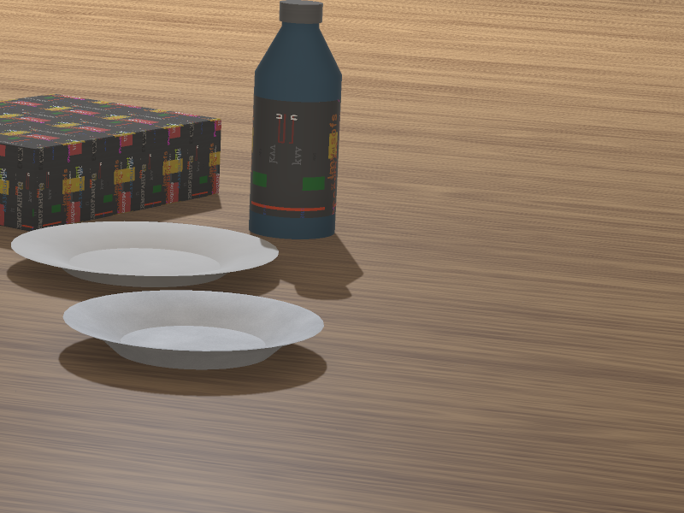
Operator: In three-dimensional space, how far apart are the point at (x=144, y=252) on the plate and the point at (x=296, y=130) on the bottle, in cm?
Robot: 14.7 cm
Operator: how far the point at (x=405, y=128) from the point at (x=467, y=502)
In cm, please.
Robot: 111.5 cm
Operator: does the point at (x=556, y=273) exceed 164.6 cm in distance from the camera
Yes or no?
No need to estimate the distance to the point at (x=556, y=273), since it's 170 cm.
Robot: yes
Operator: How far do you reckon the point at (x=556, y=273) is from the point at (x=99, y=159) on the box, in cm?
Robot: 35.9 cm
